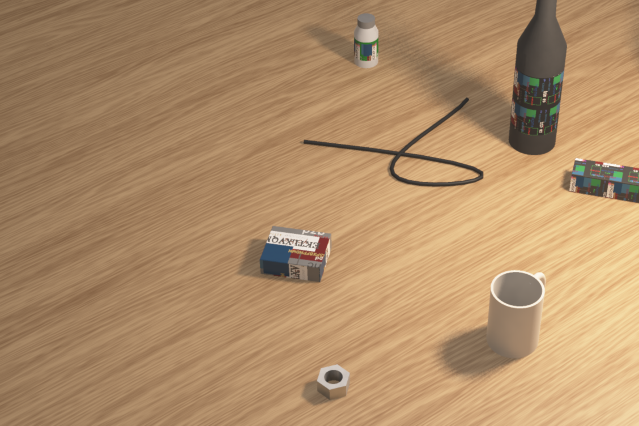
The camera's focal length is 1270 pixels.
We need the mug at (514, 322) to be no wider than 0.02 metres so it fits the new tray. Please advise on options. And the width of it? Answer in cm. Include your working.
Depth ≈ 166.0 cm
Opposite edges: (488, 311), (541, 316)
Apparent size = √((541 - 488)² + (316 - 311)²) = 53 px
Real size = depth × apparent size / focal length = 166.0 × 53 / 1270 = 6.9 cm
